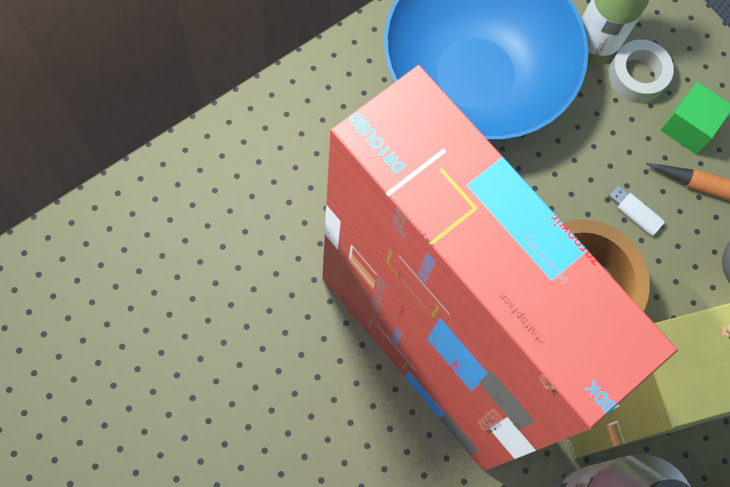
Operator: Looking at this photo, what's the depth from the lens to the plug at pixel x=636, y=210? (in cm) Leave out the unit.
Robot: 82.8
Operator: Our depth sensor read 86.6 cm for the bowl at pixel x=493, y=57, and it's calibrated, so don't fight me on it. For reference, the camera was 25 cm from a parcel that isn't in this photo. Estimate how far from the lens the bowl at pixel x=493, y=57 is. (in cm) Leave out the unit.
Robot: 86.6
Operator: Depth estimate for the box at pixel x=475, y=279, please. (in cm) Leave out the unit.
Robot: 49.4
